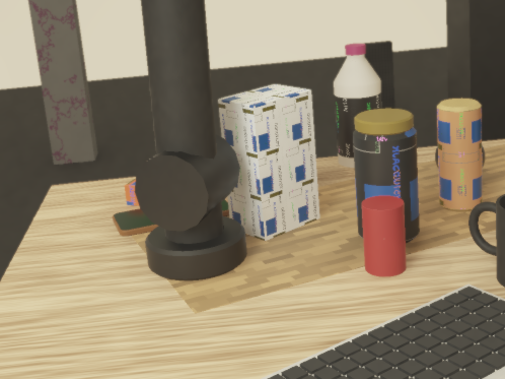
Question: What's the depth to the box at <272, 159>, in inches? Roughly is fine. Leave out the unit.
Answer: 38

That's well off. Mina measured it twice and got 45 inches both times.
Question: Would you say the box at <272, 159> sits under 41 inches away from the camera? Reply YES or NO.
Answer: NO

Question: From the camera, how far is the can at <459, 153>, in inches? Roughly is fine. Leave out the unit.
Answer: 46

